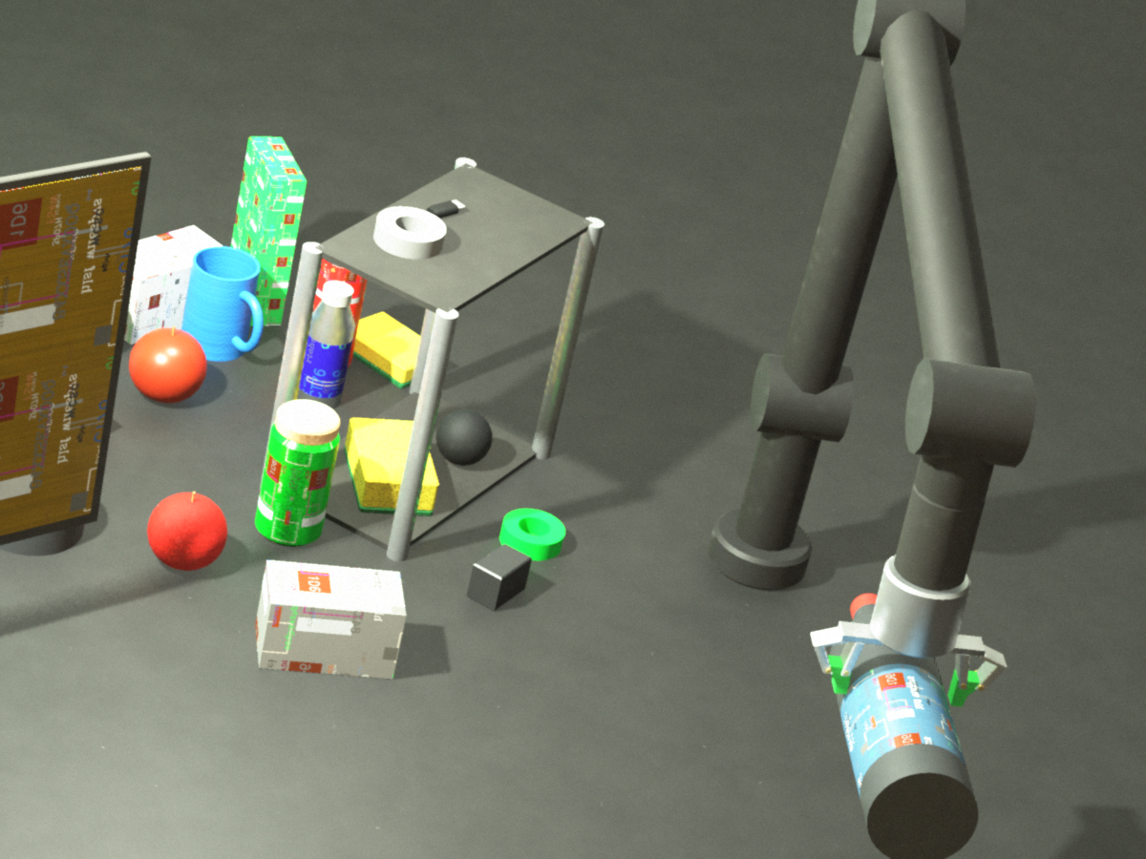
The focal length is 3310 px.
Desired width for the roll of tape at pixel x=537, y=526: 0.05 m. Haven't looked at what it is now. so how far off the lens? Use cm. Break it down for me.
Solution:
True size ≈ 6.0 cm
Opposite edges: (503, 527), (562, 541)
Apparent size = √((562 - 503)² + (541 - 527)²) = 61 px
Depth = focal length × true size / apparent size = 3310 × 6.0 / 61 = 325.6 cm
